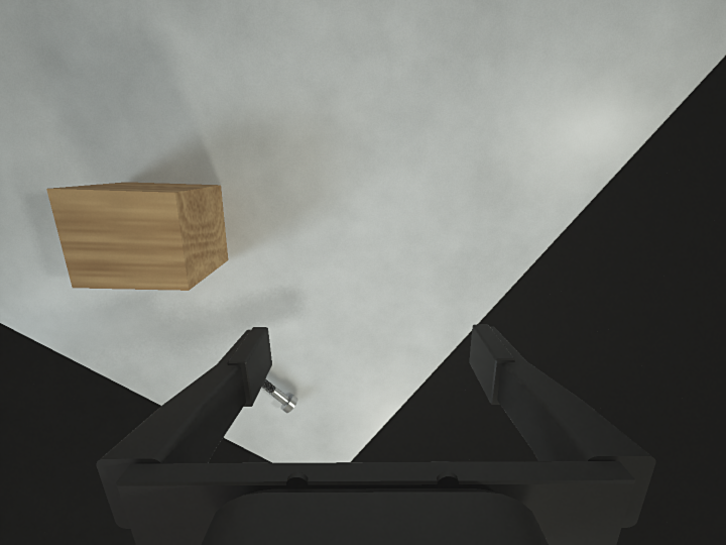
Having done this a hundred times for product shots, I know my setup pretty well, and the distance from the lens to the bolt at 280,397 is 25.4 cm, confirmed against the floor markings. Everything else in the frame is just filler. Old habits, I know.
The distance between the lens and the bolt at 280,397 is 25.4 cm.
